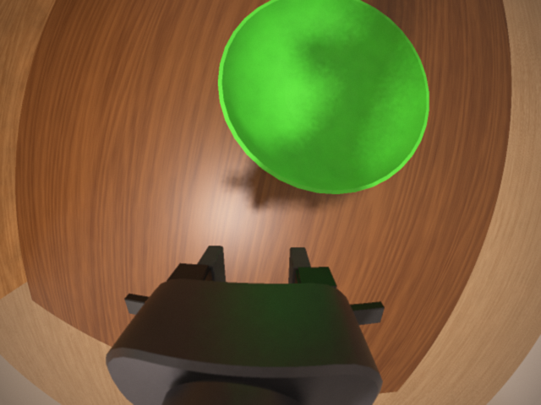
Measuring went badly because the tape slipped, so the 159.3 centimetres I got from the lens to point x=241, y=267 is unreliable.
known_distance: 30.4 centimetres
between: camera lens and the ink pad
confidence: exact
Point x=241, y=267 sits 25.3 centimetres from the camera.
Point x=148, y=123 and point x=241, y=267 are 18.3 centimetres apart.
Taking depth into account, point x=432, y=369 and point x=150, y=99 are 262.8 centimetres apart.
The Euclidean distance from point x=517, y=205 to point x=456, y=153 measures 195.9 centimetres.
